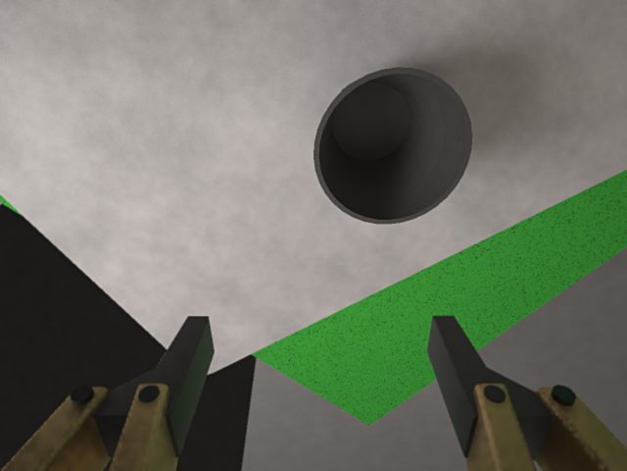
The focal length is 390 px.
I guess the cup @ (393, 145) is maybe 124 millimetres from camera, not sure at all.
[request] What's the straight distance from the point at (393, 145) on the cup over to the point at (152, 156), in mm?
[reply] 180
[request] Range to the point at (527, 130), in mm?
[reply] 292
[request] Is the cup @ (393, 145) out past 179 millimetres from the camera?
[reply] yes
